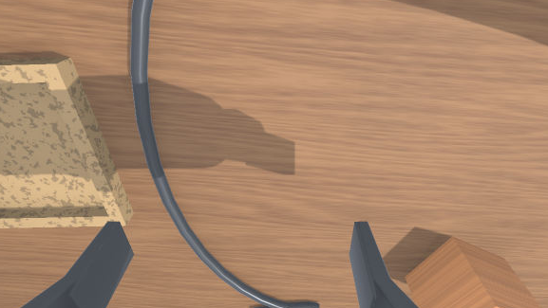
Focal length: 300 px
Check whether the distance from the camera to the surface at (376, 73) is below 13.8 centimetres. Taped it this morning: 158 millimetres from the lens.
nope
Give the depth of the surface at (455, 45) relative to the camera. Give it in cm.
14.9 centimetres
